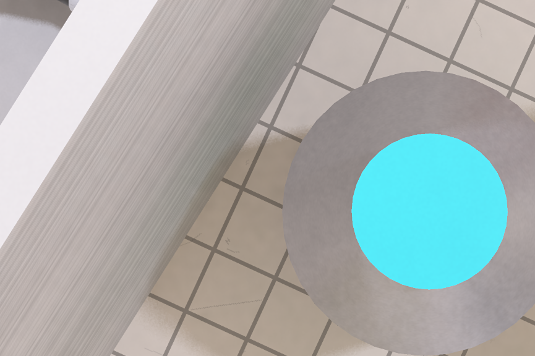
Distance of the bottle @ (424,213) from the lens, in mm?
234 mm
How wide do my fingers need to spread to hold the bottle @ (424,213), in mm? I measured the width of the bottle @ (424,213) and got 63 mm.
63 mm
